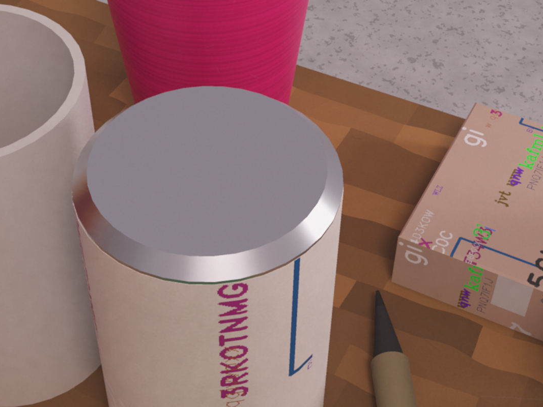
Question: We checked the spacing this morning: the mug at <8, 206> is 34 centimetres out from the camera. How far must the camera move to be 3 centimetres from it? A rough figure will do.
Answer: 31 centimetres.

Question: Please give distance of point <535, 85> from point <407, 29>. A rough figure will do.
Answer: Approx. 28 centimetres.

